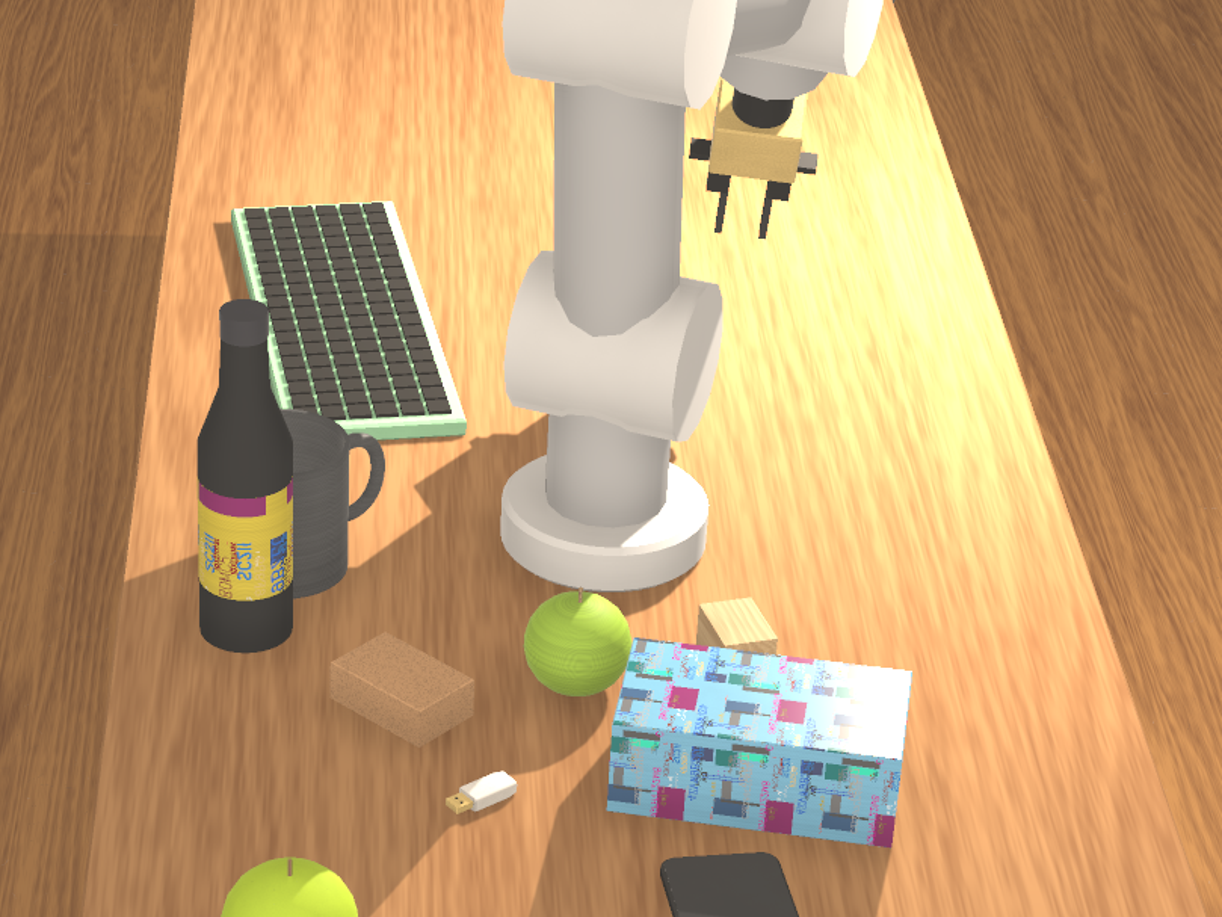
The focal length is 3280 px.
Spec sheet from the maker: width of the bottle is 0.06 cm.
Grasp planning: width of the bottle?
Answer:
That 0.06 cm doesn't fit this picture. I'd estimate 0.06 m.
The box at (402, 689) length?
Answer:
0.09 m
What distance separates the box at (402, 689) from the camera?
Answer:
2.01 m
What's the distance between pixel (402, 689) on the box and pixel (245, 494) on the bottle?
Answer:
0.16 m
